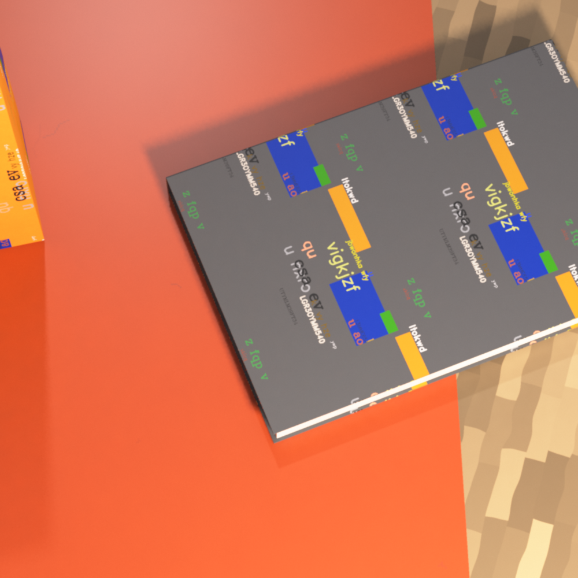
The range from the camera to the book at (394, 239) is 85 cm.
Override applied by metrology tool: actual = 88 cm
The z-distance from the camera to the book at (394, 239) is 88 cm.
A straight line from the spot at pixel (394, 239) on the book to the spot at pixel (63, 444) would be 18 cm long.
